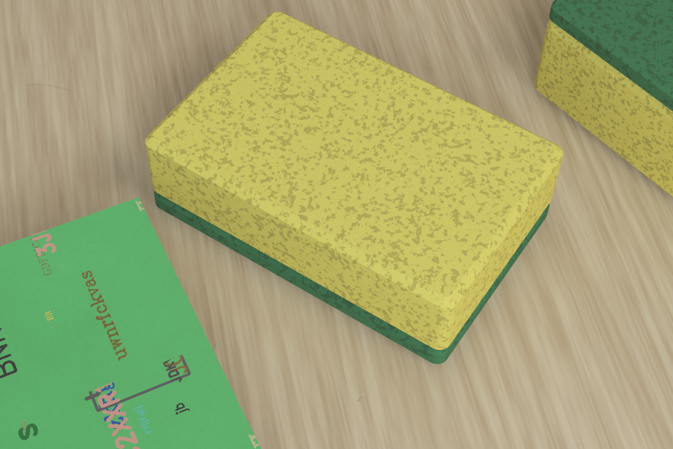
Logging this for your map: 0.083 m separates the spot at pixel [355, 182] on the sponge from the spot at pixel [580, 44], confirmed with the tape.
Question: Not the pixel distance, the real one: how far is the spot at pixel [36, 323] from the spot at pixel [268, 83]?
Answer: 0.092 m

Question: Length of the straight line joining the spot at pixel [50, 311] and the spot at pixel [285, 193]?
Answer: 0.066 m

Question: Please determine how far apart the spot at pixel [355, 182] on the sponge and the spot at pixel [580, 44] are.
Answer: 0.083 m

